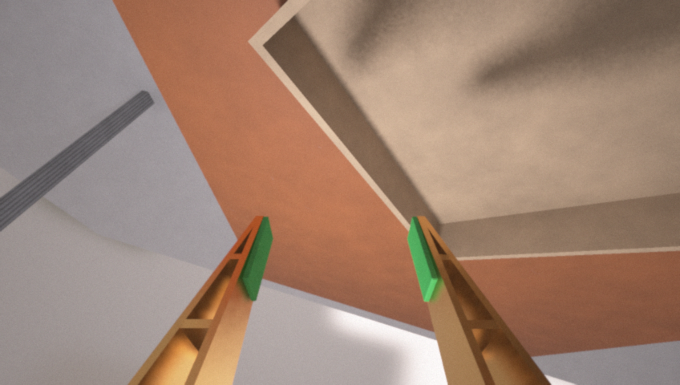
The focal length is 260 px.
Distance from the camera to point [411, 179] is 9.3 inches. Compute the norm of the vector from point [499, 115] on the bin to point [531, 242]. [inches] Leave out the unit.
4.5
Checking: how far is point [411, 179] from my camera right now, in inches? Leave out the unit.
9.3
